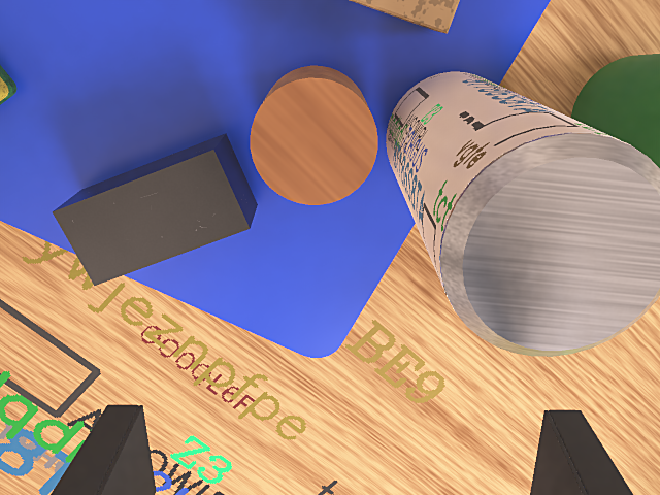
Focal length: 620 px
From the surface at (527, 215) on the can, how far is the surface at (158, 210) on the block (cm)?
They're about 15.1 centimeters apart.

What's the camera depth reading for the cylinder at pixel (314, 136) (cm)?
Depth: 21.2 centimeters.

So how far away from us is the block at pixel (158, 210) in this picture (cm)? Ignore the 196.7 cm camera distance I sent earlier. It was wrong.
It's about 23.5 centimeters away.

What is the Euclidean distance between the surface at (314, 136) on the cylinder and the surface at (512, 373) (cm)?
approx 16.3 centimeters

